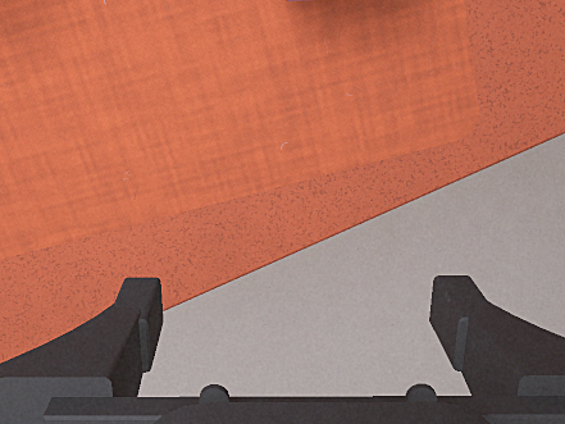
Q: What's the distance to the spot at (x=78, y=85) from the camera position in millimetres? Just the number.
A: 298
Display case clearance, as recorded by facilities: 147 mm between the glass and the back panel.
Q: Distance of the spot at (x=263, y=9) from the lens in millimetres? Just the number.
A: 292
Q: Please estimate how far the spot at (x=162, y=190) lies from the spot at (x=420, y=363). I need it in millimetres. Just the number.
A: 976
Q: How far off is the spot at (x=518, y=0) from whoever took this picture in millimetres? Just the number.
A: 300
